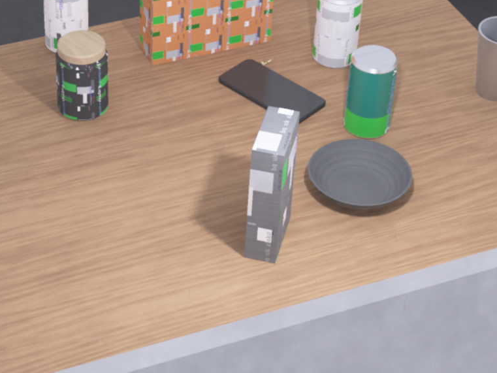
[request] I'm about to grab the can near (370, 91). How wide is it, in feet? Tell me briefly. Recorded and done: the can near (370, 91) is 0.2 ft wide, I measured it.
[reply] 0.2 ft wide.
